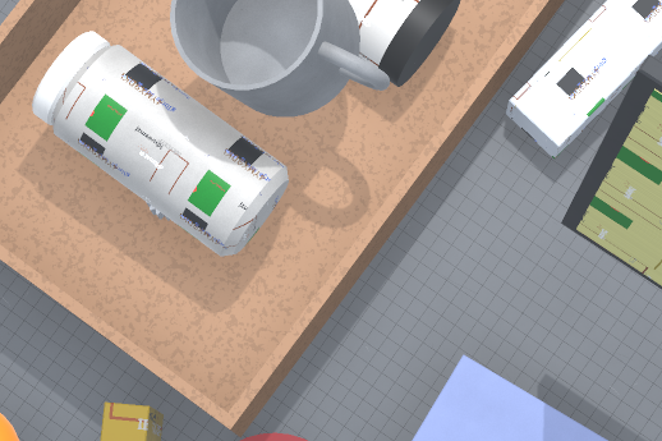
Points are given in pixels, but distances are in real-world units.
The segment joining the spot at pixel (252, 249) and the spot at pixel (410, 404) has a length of 0.14 meters.
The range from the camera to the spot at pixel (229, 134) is 1.133 meters.
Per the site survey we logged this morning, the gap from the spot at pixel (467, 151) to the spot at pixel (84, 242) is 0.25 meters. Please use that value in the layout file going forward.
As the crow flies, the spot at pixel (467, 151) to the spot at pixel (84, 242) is 0.25 meters.
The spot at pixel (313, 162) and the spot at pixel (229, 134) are 0.085 meters apart.
